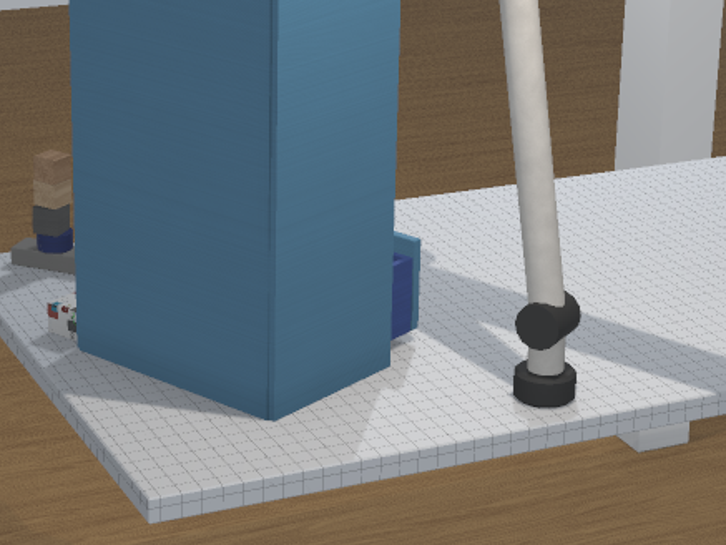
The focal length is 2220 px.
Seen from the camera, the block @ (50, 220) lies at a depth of 2.82 meters.
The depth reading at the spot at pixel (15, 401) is 4.38 meters.
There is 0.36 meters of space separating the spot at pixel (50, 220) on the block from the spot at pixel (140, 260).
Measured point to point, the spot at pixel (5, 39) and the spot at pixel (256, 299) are 4.7 meters apart.
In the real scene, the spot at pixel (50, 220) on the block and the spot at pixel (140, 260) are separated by 0.36 meters, point to point.
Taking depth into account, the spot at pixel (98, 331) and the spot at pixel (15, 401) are 1.87 meters apart.
